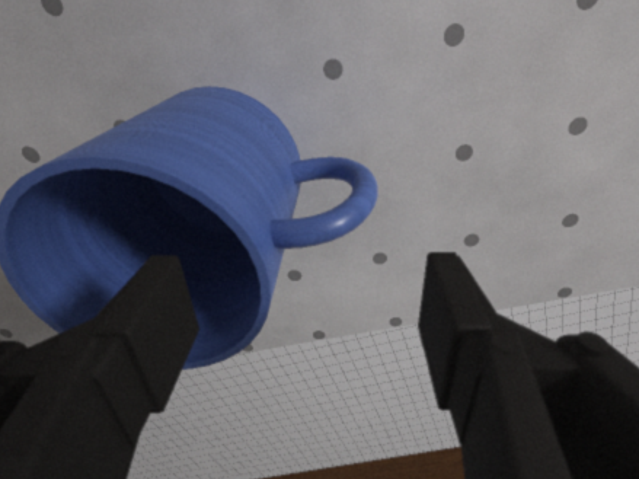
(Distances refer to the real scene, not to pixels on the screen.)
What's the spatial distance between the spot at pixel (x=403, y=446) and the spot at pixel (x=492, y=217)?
0.241 m
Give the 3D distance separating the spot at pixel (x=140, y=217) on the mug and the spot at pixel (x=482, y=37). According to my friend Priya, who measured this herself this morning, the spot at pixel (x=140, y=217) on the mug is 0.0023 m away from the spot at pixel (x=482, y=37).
Roughly 0.177 m. The 0.0023 m figure must have the wrong number or unit.
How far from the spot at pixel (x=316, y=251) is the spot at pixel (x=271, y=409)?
0.169 m
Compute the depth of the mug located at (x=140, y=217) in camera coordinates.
0.184 m
